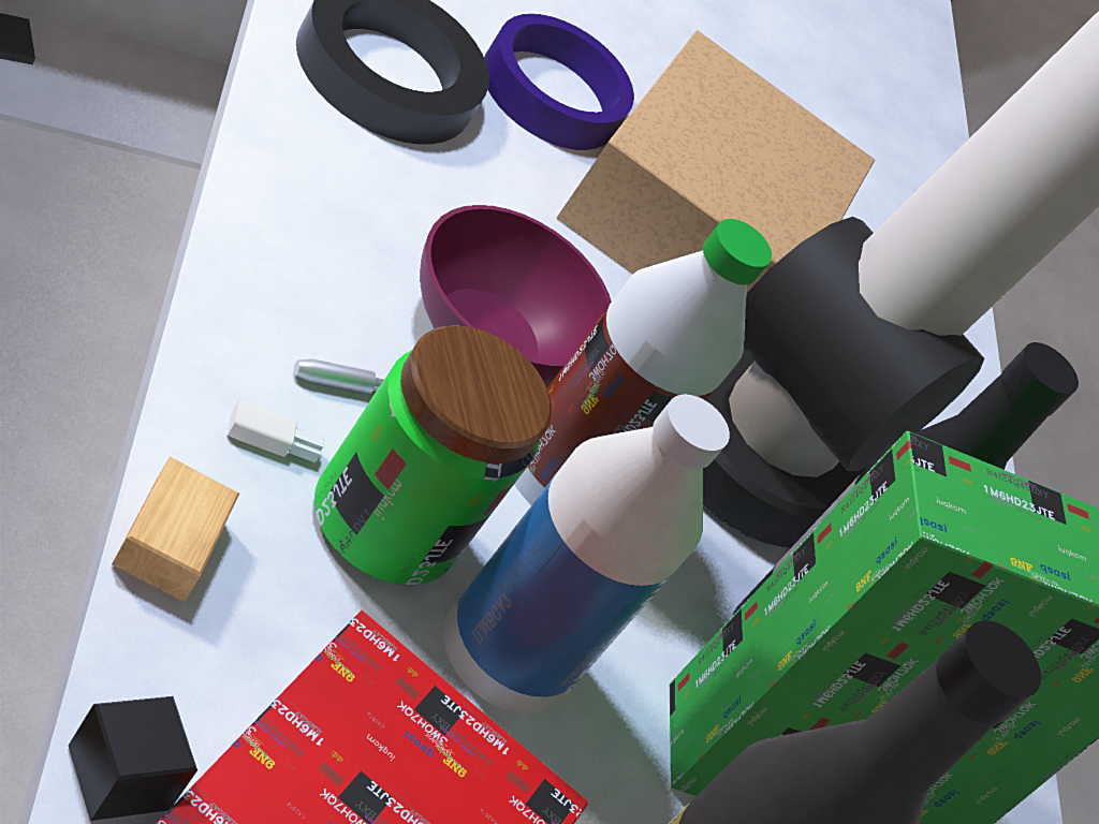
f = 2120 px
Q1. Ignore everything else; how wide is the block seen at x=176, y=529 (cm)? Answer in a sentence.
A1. I'd estimate 3.6 cm.

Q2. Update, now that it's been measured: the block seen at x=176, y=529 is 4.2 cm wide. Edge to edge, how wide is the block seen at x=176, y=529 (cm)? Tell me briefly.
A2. 4.2 cm

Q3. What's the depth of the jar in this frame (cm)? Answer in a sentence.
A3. The depth is 109.1 cm.

